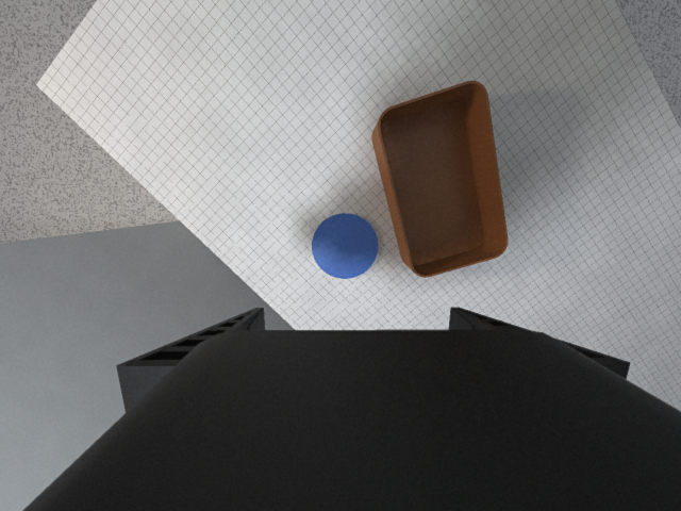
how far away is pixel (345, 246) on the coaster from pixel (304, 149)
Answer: About 5.8 inches apart.
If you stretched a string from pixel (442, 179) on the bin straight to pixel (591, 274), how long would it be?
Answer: That's roughly 11.4 inches.
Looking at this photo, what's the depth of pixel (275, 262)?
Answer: Close to 14.2 inches.
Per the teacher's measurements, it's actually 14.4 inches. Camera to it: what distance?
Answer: I'll go with the given 14.4 inches.
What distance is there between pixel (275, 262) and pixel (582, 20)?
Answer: I get 20.5 inches.
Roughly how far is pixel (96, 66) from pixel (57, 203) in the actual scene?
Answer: Straight line: 45.7 inches.
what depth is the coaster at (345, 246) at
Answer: It's 14 inches away.
